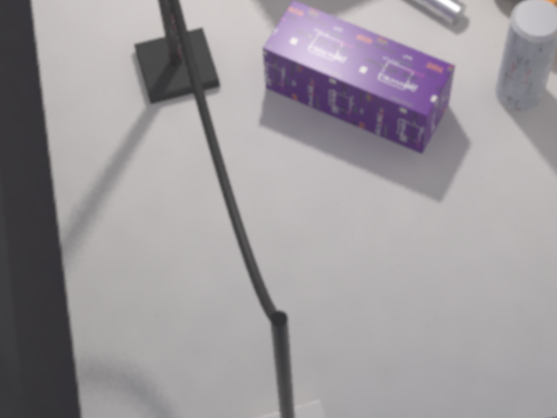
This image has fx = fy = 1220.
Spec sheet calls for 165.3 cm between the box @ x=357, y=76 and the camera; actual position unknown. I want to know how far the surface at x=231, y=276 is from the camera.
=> approx. 124 cm
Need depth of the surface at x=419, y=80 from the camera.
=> approx. 125.2 cm
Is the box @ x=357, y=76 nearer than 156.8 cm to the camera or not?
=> yes
